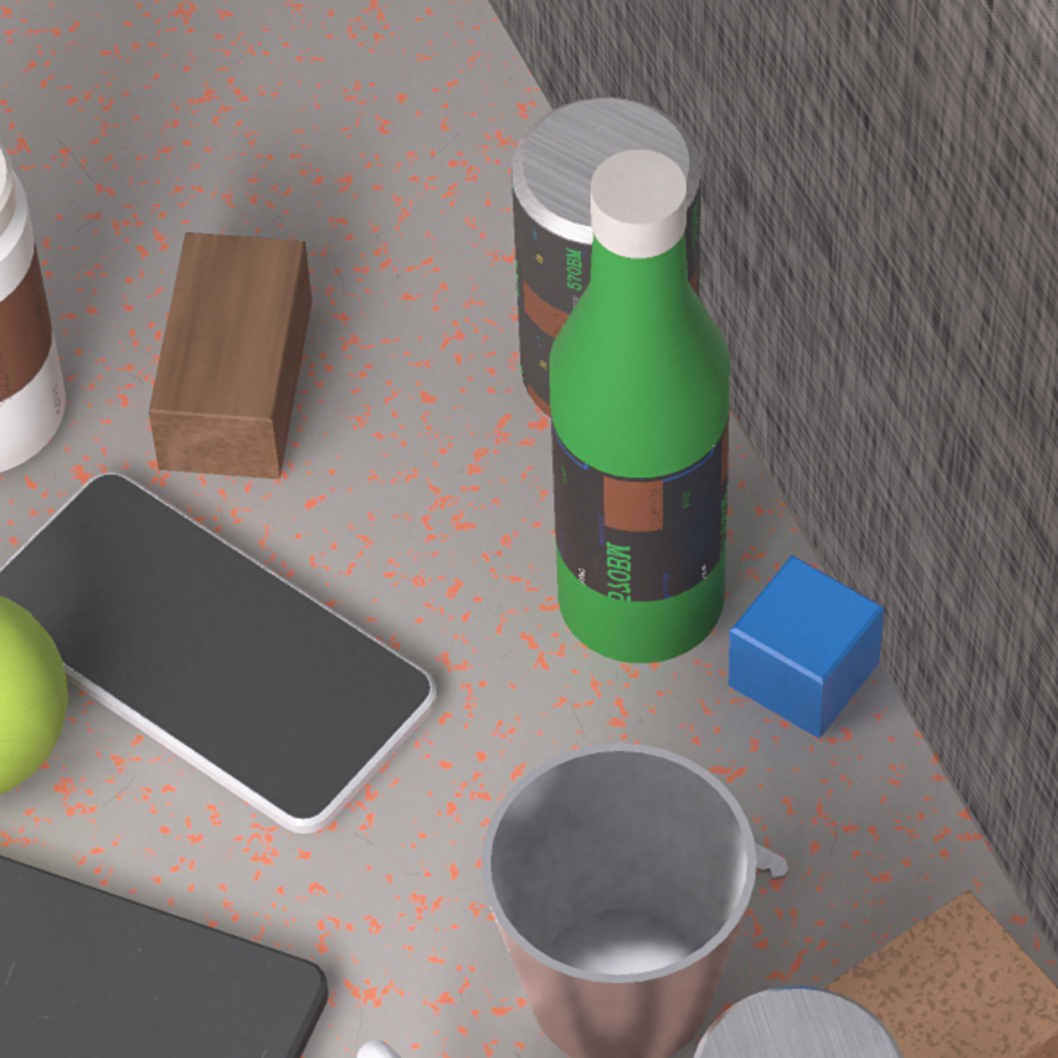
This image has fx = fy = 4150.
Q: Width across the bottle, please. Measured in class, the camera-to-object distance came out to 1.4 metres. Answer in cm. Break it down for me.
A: Depth ≈ 140.0 cm, as given
Opposite edges: (551, 407), (728, 407)
Span in the image = 728 − 551 = 177 px
Real span = depth × span in the image ÷ focal length = 140.0 × 177 ÷ 4150 = 6.0 cm
